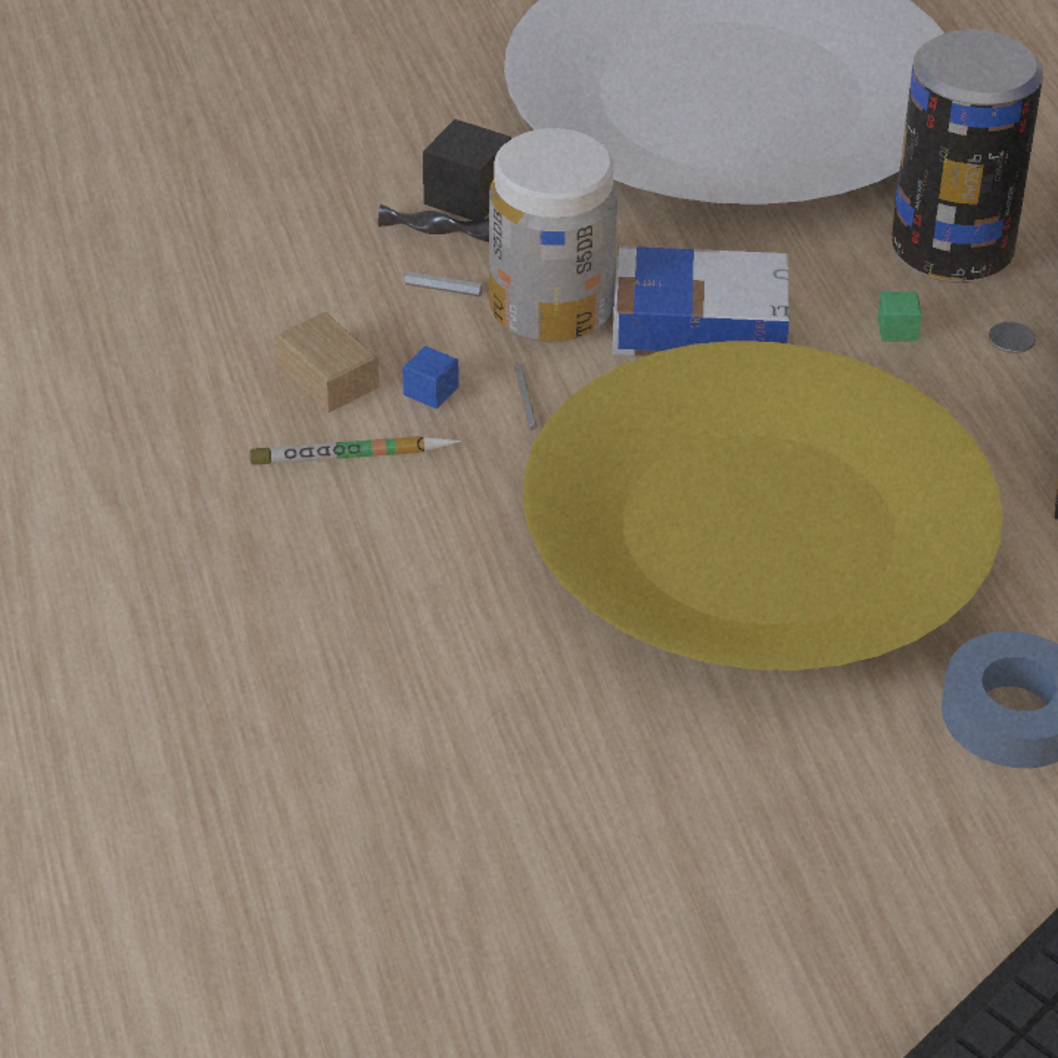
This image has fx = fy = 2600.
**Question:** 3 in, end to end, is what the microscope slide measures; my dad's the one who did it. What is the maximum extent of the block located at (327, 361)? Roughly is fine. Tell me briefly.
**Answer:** Roughly 2 in.

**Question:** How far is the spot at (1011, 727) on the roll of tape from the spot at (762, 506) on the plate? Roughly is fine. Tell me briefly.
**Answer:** Just about 7 in.

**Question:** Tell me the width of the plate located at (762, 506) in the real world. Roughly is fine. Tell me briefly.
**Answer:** Approximately 9 in.

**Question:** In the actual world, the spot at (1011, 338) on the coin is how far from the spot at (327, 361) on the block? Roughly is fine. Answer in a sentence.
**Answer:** That's roughly 14 in.

